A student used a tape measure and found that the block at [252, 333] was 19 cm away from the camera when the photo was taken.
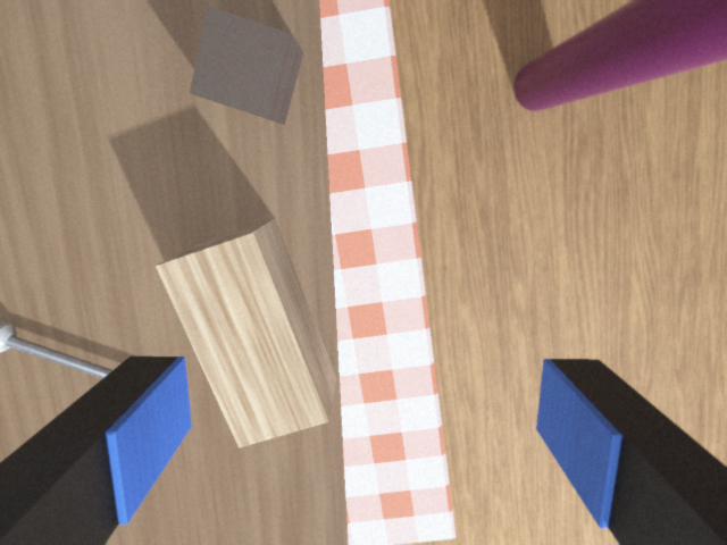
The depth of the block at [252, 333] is 19 cm.
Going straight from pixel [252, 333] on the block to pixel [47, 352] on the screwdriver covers 12 cm.
